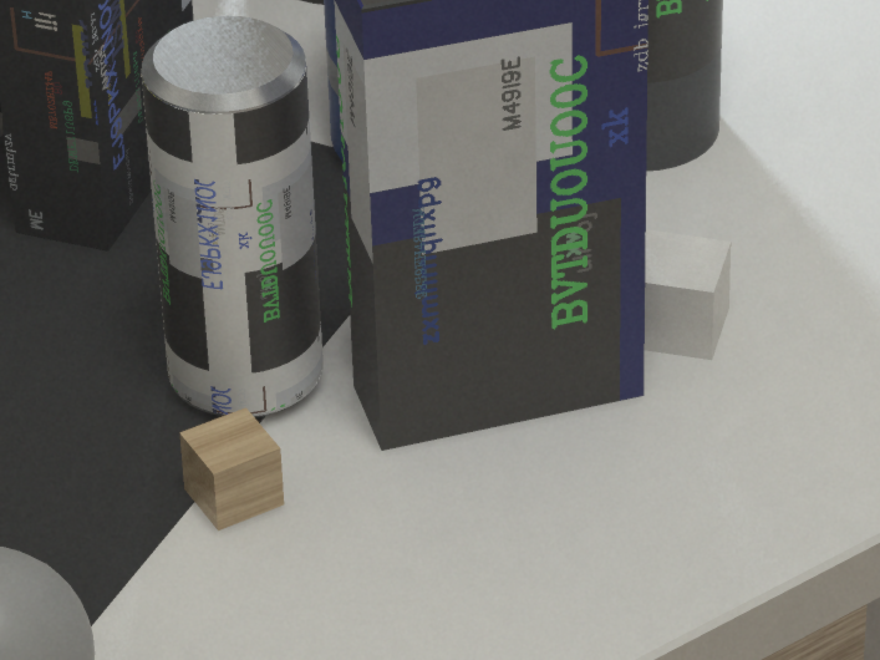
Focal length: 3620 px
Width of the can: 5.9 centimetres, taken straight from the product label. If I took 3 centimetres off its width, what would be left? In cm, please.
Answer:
2.9
